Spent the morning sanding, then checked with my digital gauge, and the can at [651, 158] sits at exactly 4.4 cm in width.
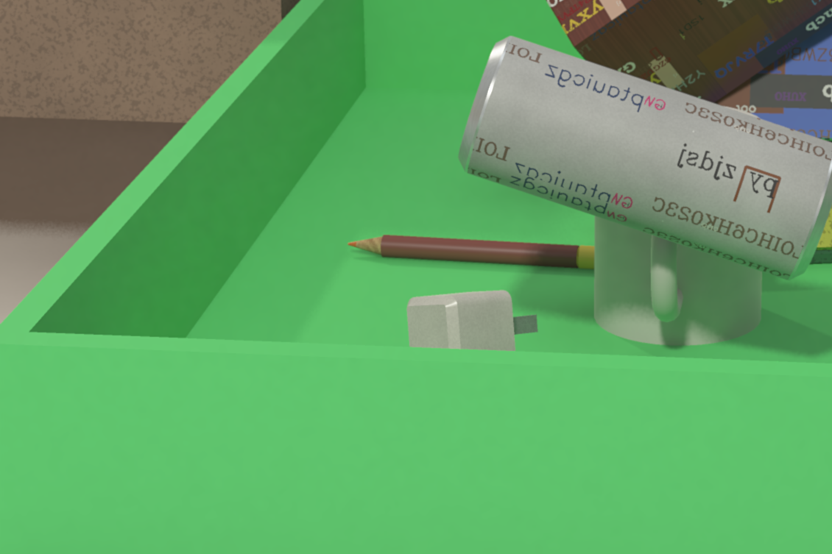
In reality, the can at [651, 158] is 4.4 cm wide.
